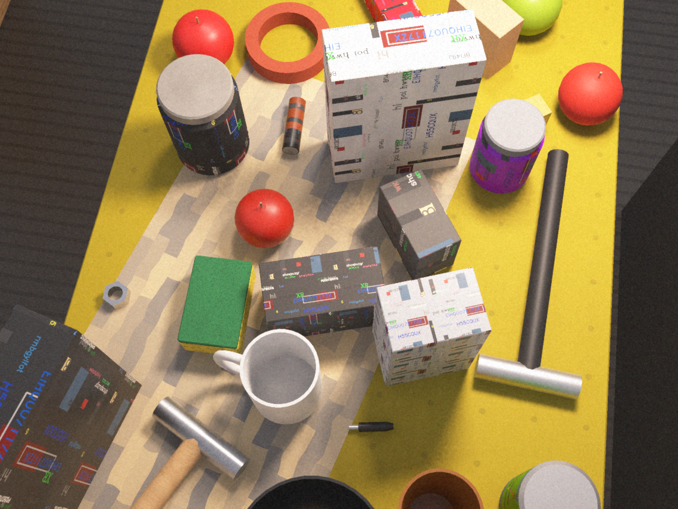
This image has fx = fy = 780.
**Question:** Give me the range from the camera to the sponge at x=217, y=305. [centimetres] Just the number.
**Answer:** 84.5

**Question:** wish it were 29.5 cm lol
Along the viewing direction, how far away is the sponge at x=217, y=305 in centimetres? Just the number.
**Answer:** 84.5

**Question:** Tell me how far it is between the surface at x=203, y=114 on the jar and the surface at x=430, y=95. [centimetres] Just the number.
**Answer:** 23.9

